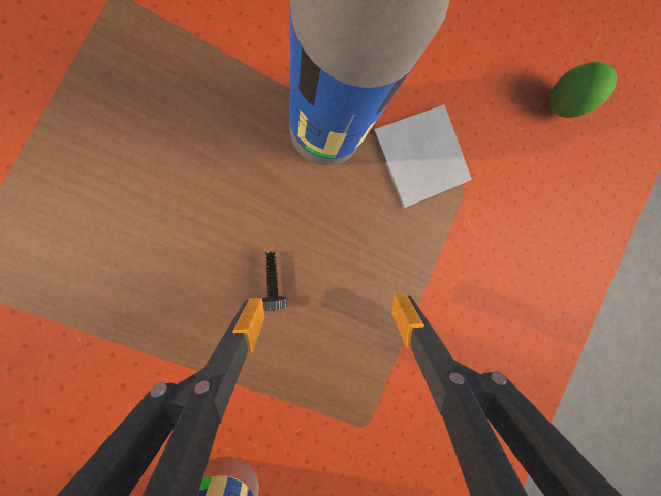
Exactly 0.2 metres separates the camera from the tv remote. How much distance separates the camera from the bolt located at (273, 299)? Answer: Roughly 0.169 metres.
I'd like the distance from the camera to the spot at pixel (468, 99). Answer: Its depth is about 0.211 metres.
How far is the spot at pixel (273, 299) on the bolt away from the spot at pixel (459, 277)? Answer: They're about 0.157 metres apart.
